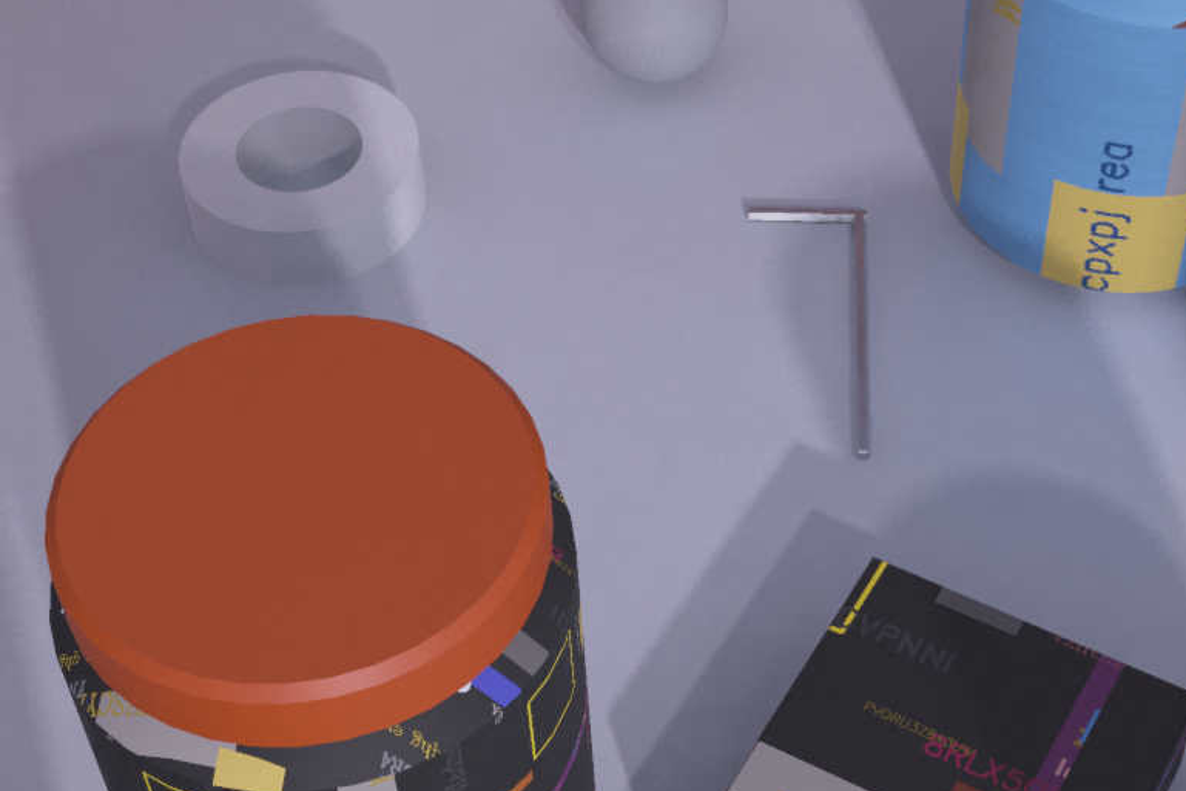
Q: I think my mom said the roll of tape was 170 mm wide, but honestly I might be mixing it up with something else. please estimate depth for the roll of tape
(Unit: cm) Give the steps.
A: True span ≈ 5.9 cm
Edge pixels: (185, 198), (419, 159)
Span in the image = sqrt((419 - 185)^2 + (198 - 159)^2) = 237 px
Focal length ≈ 2280 px
Distance = focal length * true span / span in the image = 2280 * 5.9 / 237 = 56.8 cm
